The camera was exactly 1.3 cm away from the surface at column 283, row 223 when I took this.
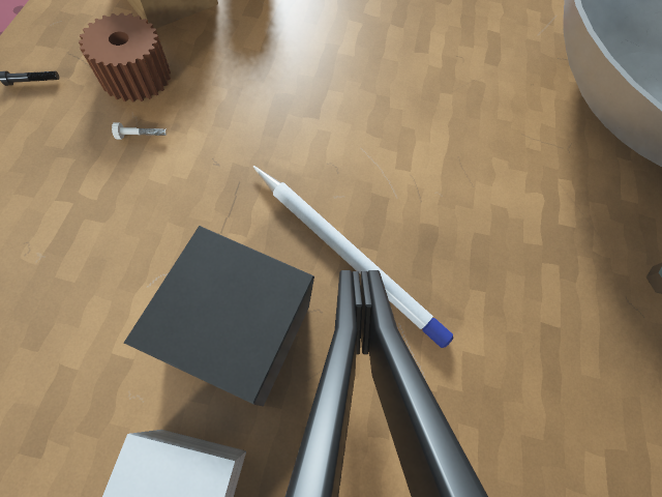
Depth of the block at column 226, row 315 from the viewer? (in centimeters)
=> 11.2 cm
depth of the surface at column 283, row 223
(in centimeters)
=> About 17 cm, going by the photo. Is 1.3 cm a typo?
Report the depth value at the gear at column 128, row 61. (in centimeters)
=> 16.9 cm
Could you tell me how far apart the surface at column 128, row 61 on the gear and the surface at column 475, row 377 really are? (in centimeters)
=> 19.6 cm
